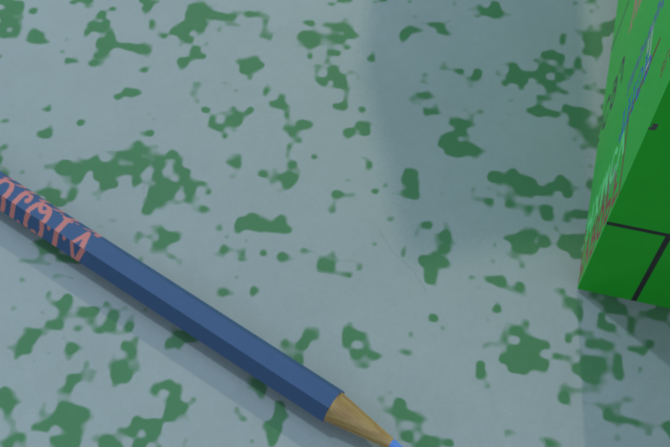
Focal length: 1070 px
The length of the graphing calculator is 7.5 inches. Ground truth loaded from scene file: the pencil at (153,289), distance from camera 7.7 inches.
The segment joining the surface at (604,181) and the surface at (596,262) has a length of 0.6 inches.
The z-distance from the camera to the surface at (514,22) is 9.4 inches.
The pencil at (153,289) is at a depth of 7.7 inches.
